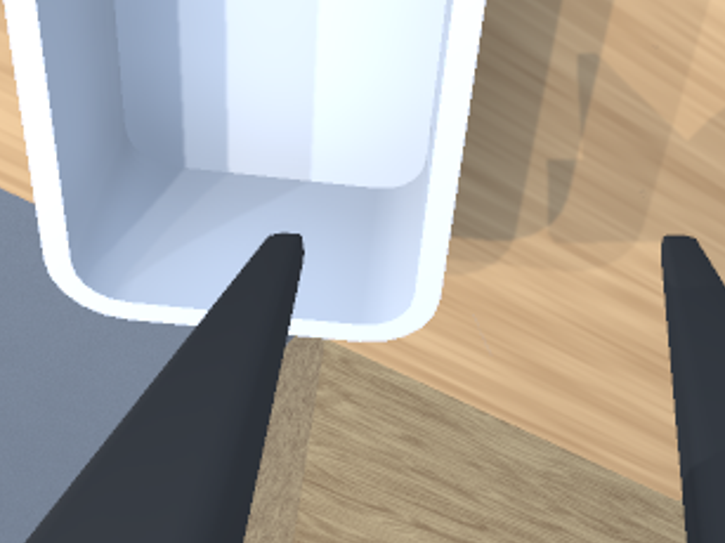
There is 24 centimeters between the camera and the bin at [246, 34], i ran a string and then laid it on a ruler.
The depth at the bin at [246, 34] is 24 centimeters.
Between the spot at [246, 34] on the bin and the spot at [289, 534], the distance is 93.8 centimeters.
